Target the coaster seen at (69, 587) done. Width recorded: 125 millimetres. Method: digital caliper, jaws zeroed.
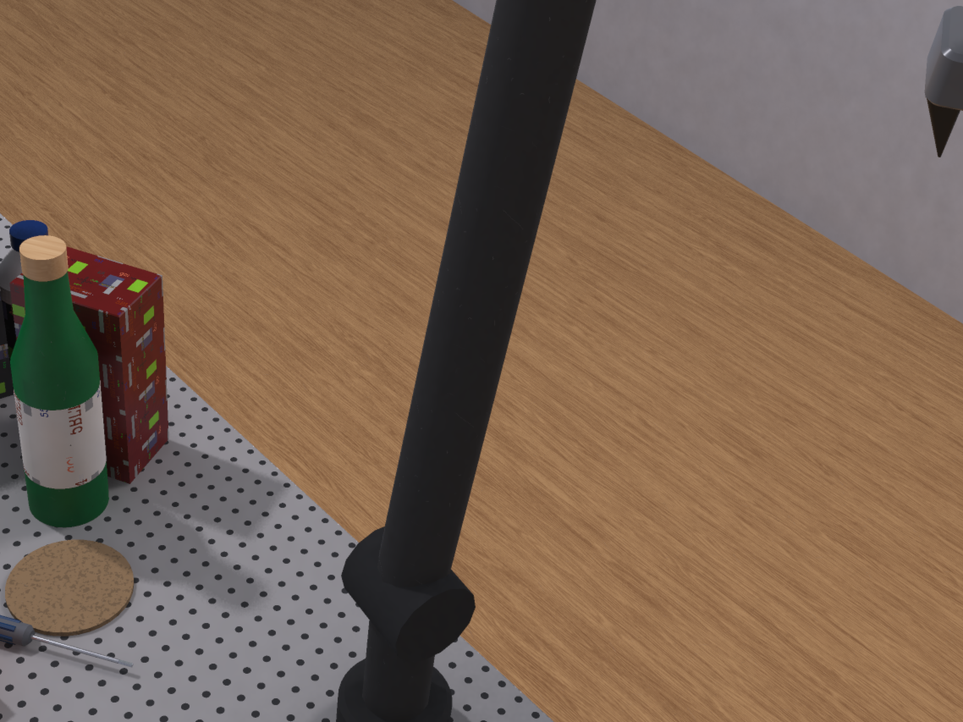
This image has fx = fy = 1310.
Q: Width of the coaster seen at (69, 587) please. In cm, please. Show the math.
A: Actual size = 12.5 cm (as stated)
Answer: 12.5 cm
